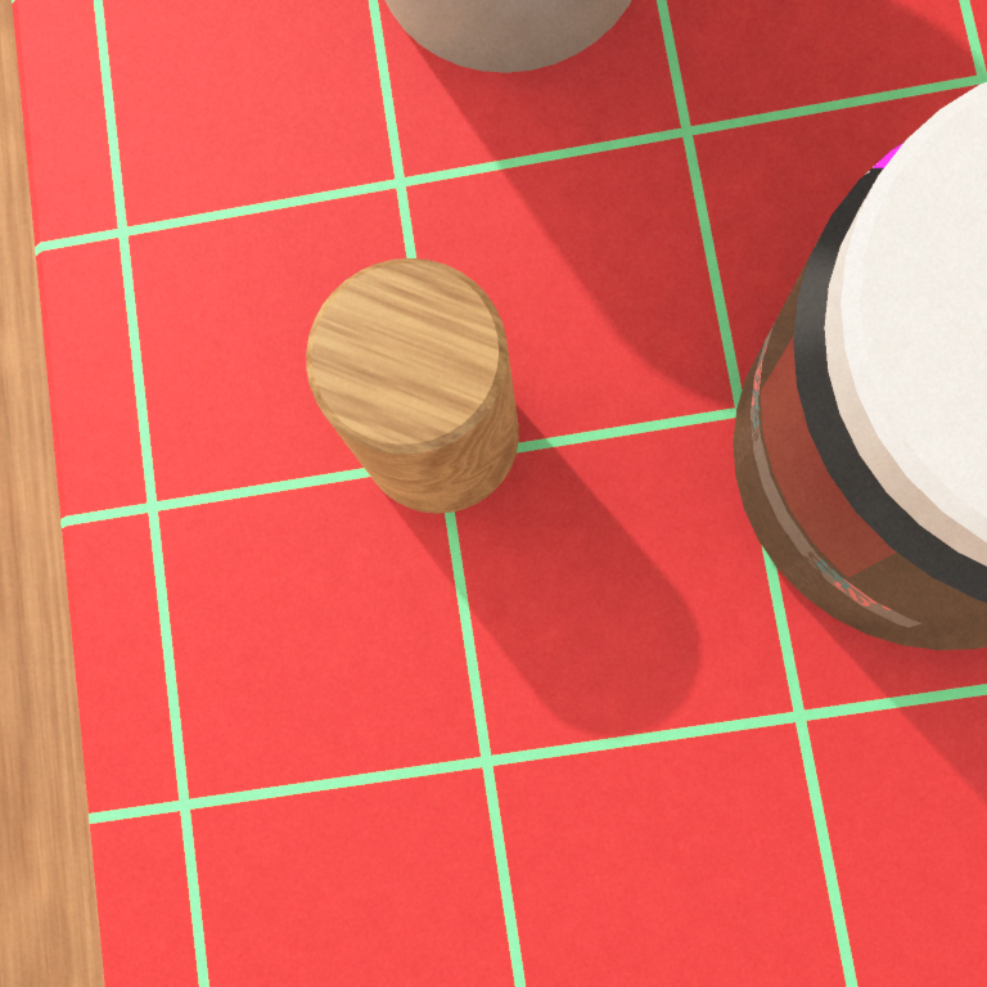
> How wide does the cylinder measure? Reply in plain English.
The width across the cylinder works out to 3 centimeters.
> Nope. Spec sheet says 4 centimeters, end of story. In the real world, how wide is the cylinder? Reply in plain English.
The true width of the cylinder is 4 centimeters.
